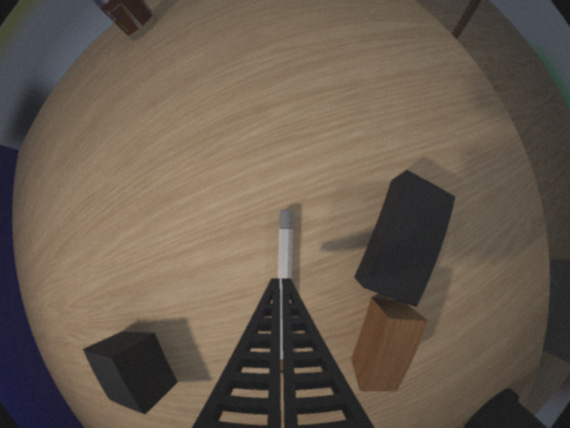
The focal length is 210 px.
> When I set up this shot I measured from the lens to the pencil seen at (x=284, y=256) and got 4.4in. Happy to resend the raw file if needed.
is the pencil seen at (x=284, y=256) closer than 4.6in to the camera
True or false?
true
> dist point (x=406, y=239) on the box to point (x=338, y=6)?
8.4in
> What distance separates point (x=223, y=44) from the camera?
5.5in from the camera.
